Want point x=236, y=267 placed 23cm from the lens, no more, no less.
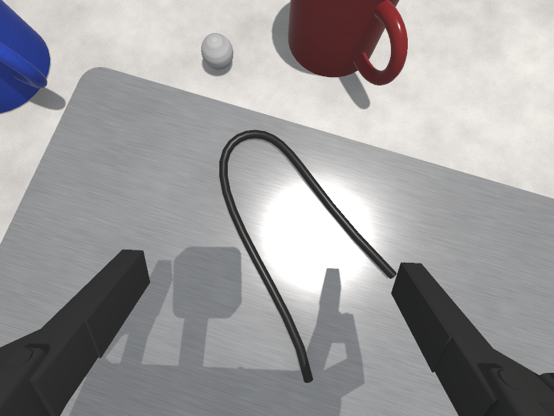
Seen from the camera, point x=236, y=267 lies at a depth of 19.4cm.
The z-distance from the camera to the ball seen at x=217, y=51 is 20cm.
